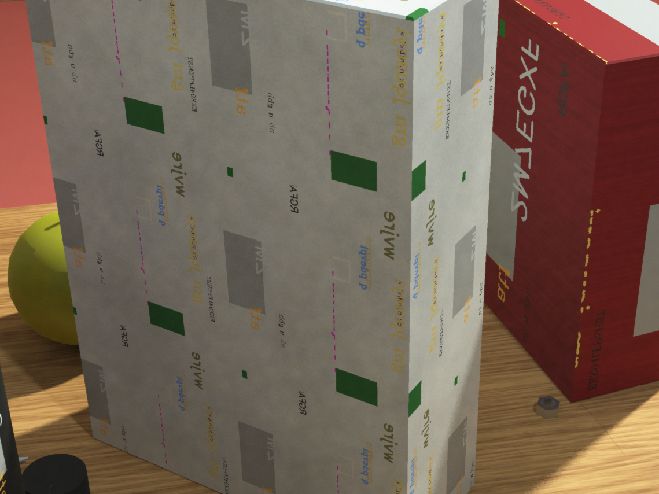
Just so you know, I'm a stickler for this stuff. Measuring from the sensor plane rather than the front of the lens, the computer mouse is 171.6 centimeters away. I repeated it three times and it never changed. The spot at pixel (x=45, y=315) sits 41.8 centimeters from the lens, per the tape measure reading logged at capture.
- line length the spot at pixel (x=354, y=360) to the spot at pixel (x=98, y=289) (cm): 8.9
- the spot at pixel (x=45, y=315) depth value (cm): 41.8
